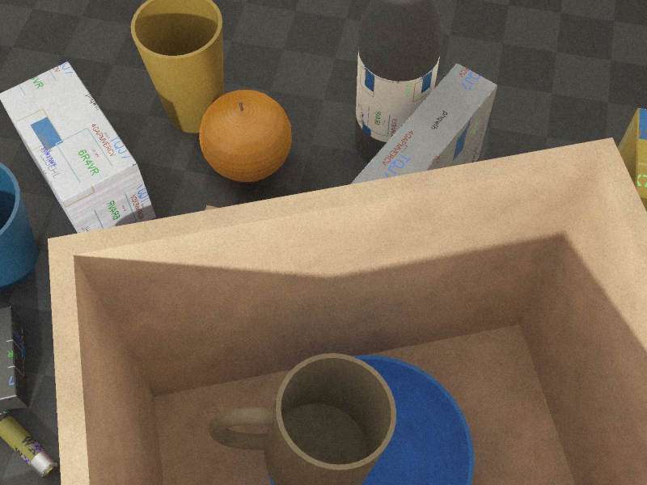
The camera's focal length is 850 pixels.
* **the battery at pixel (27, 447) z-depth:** 582 millimetres
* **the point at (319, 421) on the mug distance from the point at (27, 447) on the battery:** 205 millimetres
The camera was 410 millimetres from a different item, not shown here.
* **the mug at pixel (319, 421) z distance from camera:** 554 millimetres
